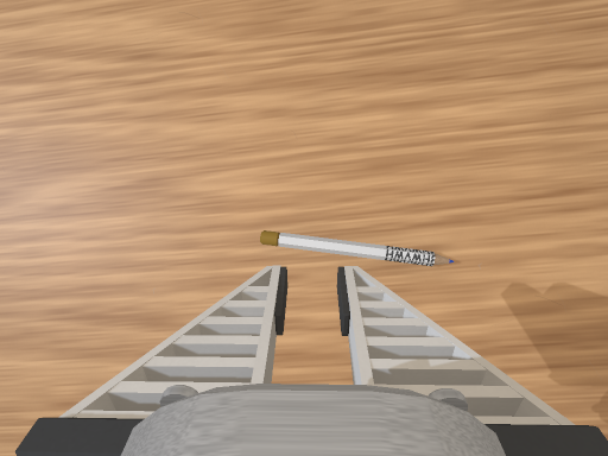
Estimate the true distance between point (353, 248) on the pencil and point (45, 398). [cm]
Just about 20 centimetres.

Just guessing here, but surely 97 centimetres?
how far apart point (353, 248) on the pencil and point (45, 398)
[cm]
About 20 centimetres.

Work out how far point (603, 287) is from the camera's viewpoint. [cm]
17.3 centimetres, roughly.

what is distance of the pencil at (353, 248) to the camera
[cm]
17.8 centimetres.

